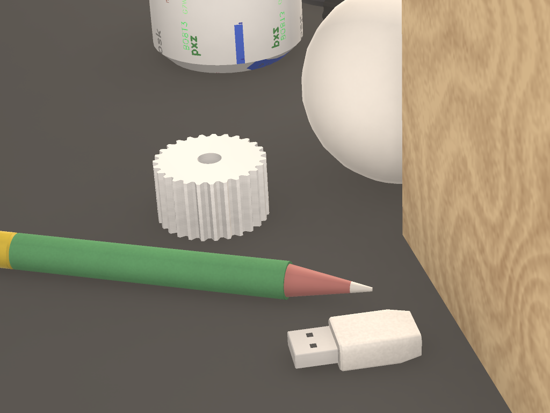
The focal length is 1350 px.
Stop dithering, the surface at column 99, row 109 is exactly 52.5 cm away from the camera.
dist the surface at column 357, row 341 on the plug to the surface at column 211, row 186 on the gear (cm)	8.4
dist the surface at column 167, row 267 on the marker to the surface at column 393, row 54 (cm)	9.6
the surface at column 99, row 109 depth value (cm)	52.5
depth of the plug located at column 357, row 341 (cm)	36.3
